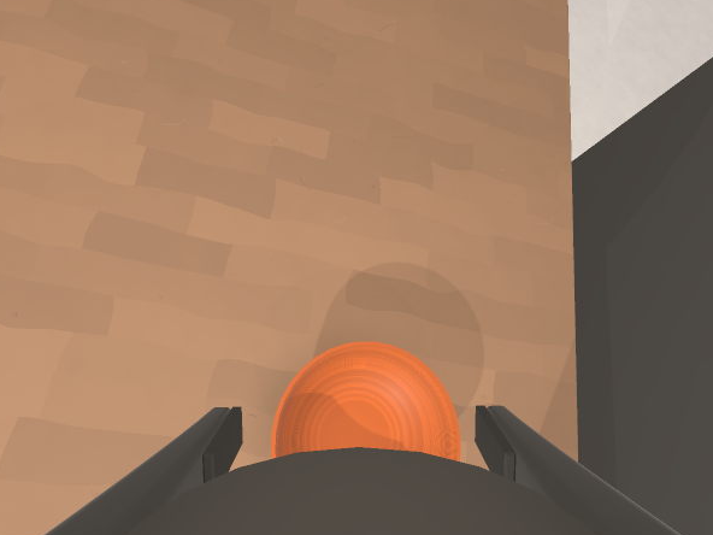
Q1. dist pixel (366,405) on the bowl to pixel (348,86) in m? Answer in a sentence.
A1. From pixel (366,405) on the bowl to pixel (348,86) it is 0.315 meters.

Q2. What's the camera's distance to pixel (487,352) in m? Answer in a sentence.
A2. The range from the camera to pixel (487,352) is 0.438 meters.

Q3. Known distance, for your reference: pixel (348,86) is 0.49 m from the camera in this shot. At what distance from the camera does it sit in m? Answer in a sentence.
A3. The range from the camera to pixel (348,86) is 0.49 meters.

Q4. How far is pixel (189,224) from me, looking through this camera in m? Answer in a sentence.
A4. The camera sees pixel (189,224) at a depth of 0.402 meters.

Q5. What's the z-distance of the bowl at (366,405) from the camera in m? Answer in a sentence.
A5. The z-distance from the camera to the bowl at (366,405) is 0.392 meters.

